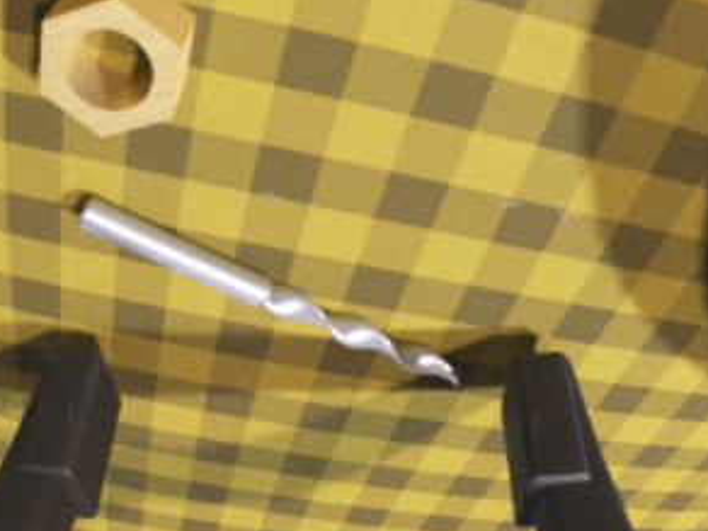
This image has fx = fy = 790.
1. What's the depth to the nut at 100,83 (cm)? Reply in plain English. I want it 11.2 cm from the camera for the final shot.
In camera coordinates, the nut at 100,83 has a depth of 9 cm.
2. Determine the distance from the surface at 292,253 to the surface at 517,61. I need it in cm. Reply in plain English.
As the crow flies, the surface at 292,253 to the surface at 517,61 is 4.2 cm.
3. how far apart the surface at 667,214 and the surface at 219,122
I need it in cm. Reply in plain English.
A straight line from the surface at 667,214 to the surface at 219,122 would be 6.4 cm long.
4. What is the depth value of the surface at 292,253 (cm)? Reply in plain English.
Seen from the camera, the surface at 292,253 lies at a depth of 11.3 cm.
